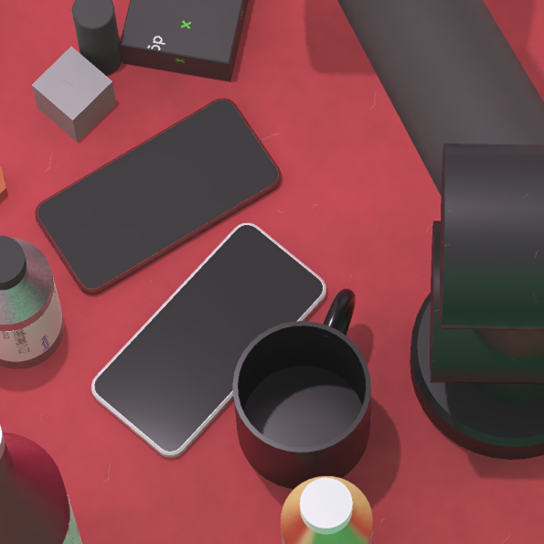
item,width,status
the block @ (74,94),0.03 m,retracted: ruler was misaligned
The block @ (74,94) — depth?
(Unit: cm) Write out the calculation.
True span ≈ 4.6 cm
Opposite edges: (49, 69), (100, 120)
Apparent span = sqrt((100 - 49)^2 + (120 - 69)^2) = 72 px
Focal length ≈ 3140 px
Depth = focal length * true span / apparent span = 3140 * 4.6 / 72 = 200.6 cm
